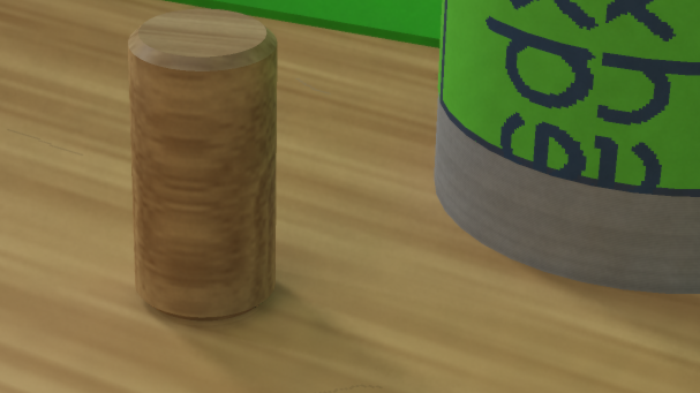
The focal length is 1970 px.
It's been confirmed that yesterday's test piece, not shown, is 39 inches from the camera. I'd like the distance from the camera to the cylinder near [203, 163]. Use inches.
9.9 inches
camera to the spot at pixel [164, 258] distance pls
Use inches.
10.2 inches
